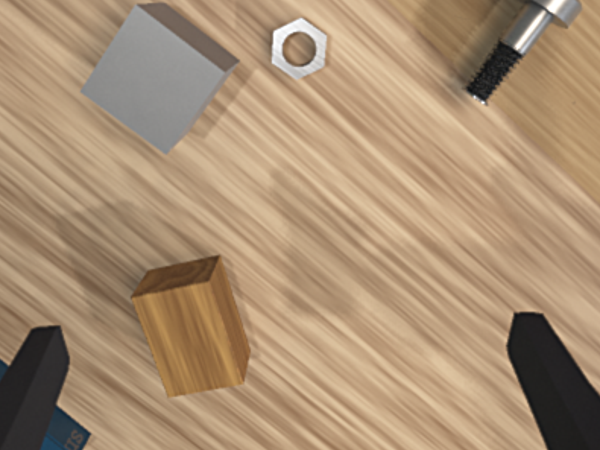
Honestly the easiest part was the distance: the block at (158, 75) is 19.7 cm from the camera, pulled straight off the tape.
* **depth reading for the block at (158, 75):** 19.7 cm
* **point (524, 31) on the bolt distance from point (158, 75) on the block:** 12.5 cm
